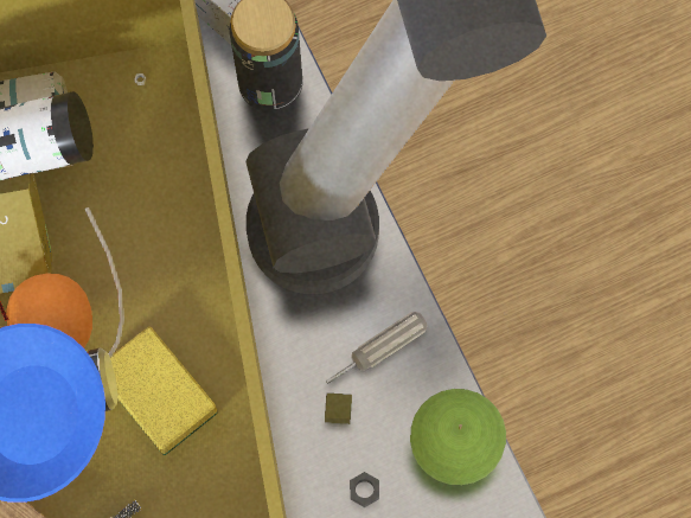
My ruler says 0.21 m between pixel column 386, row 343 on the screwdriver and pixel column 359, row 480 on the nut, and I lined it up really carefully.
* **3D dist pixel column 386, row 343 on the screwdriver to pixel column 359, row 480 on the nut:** 0.21 m
